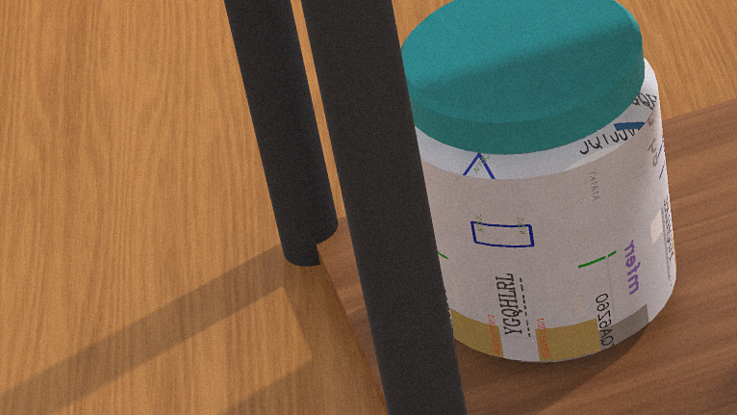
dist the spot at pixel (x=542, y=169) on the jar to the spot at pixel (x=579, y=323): 0.059m.
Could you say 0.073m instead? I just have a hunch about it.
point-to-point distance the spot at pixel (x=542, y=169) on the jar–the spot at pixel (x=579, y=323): 0.059m.
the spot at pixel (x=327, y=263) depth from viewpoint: 0.756m.
